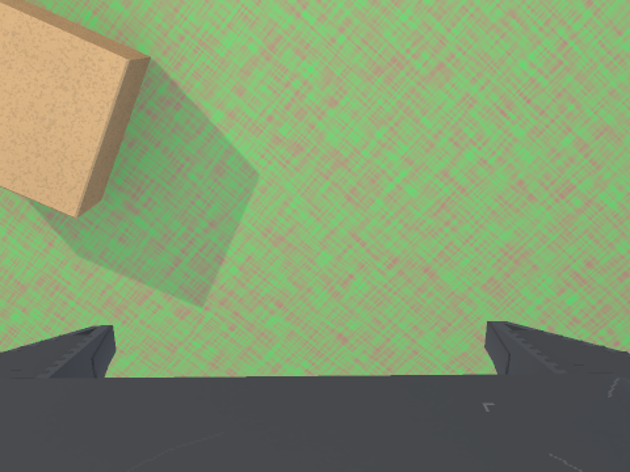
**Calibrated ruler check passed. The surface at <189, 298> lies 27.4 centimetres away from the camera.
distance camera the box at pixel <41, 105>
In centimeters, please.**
21.8

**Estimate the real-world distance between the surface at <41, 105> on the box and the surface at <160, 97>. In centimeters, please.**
4.7

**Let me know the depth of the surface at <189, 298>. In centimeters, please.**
27.4

